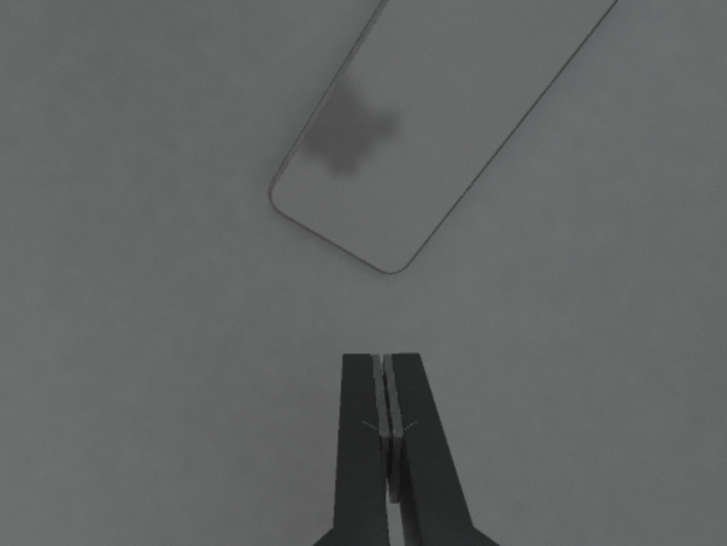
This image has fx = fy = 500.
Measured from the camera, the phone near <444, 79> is 19.7 centimeters away.
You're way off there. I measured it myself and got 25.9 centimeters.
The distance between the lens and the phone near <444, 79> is 25.9 centimeters.
